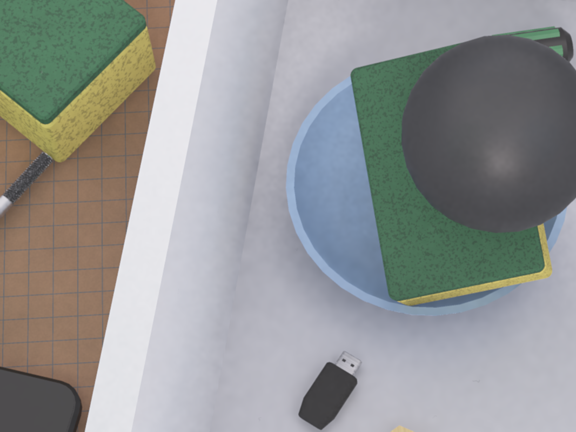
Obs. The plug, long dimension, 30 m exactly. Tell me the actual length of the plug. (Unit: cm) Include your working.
30 m can't be right, so I'll go by the picture.
Depth ≈ 63.6 cm
Opposite edges: (308, 423), (353, 356)
Span in the image = √((353 - 308)² + (423 - 356)²) = 81 px
Focal length ≈ 1750 px
Real span = depth × span in the image / focal length = 63.6 × 81 / 1750 = 2.9 cm
